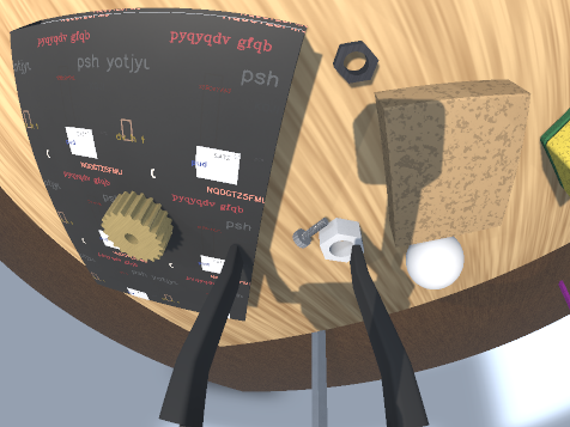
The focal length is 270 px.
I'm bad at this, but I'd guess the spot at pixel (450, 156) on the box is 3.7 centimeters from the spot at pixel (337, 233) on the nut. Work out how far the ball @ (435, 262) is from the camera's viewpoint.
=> Roughly 14 centimeters from the viewpoint.
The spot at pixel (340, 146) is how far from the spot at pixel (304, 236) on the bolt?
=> roughly 6.2 centimeters
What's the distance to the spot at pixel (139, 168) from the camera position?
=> 12 centimeters.
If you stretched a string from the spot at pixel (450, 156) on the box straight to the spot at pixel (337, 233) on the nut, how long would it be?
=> Somewhere around 7.8 centimeters.
